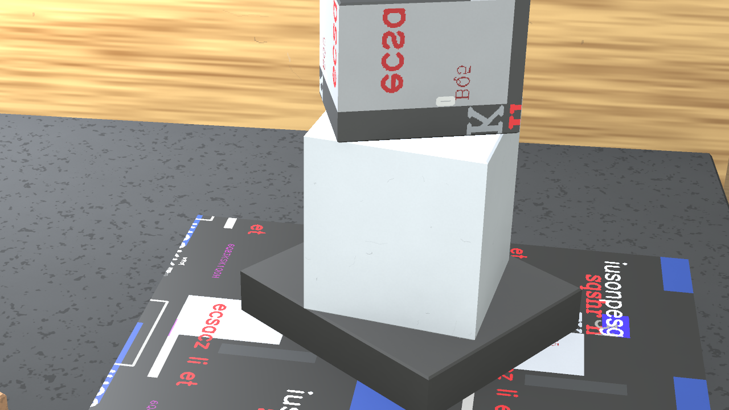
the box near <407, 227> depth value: 48.8 centimetres
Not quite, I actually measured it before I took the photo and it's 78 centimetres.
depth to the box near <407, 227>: 78 centimetres
